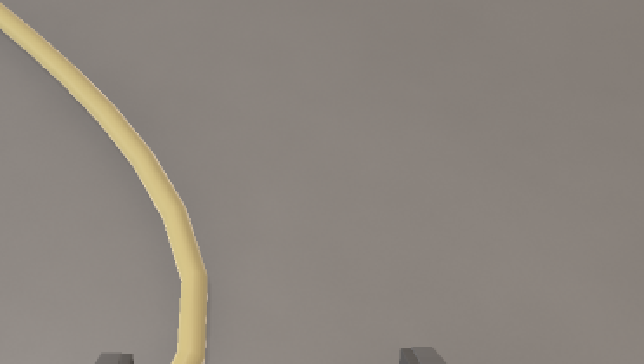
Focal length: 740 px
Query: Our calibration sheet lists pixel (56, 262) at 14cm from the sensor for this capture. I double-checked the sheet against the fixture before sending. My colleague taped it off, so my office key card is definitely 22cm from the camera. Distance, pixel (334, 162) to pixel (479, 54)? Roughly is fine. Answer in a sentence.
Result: The segment joining pixel (334, 162) and pixel (479, 54) has a length of 5cm.
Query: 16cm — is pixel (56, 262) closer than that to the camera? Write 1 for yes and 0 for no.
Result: 1
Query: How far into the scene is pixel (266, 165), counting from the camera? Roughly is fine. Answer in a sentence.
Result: Along the camera's viewing axis, pixel (266, 165) is 16cm out.
